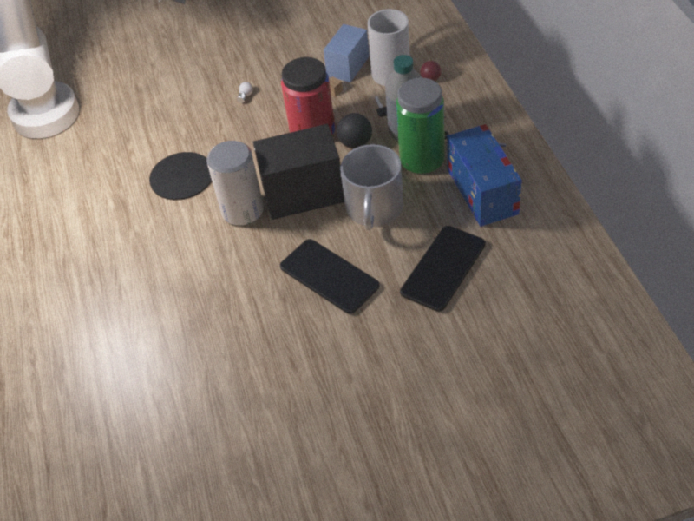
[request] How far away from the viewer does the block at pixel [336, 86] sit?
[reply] roughly 1.64 m
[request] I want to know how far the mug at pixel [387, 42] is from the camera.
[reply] roughly 1.58 m
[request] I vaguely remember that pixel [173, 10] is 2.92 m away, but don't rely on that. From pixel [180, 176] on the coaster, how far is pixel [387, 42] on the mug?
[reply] roughly 0.4 m
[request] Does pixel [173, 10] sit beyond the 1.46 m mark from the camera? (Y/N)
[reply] Y
